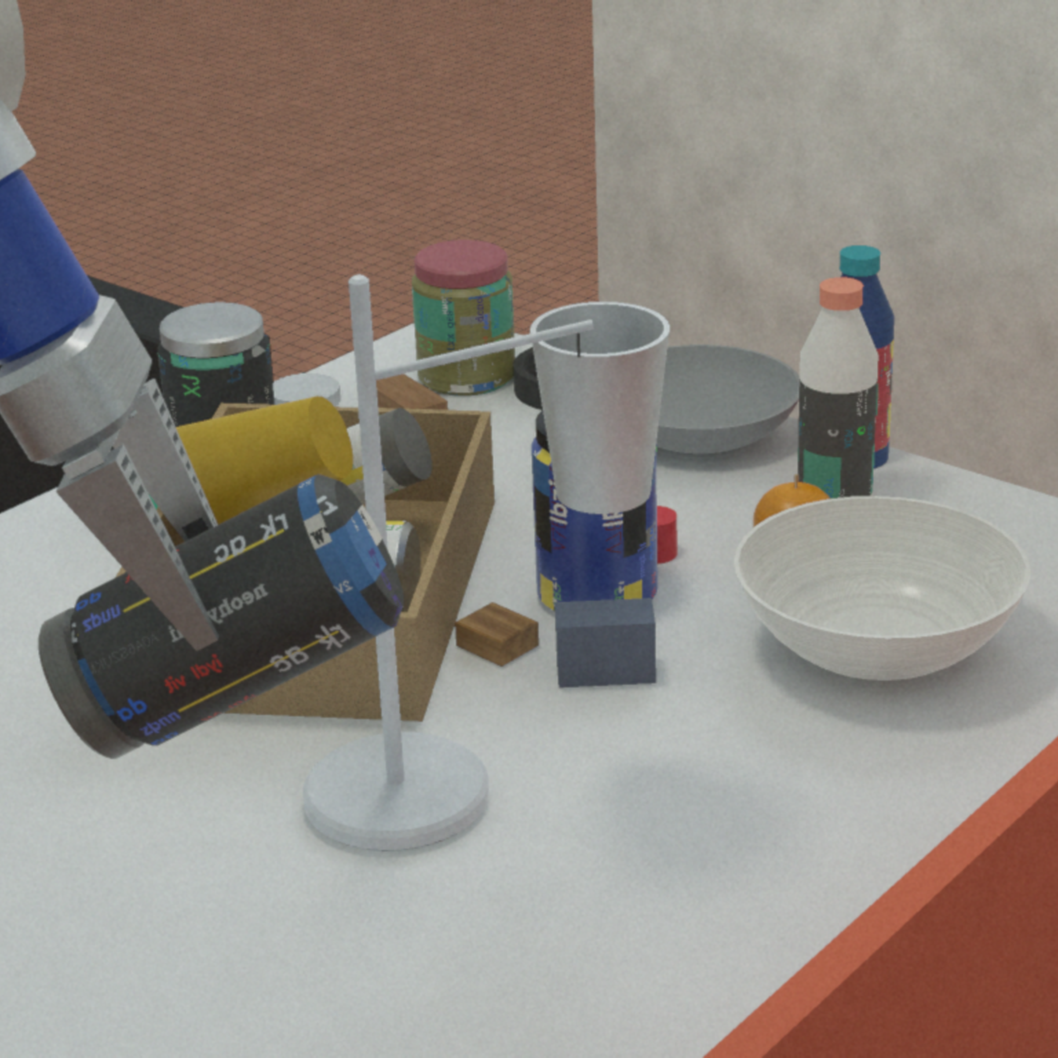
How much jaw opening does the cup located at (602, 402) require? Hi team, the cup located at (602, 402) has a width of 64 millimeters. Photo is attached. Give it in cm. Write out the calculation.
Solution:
Real size = 6.4 cm (from the question)
So the width is 6.4 cm.
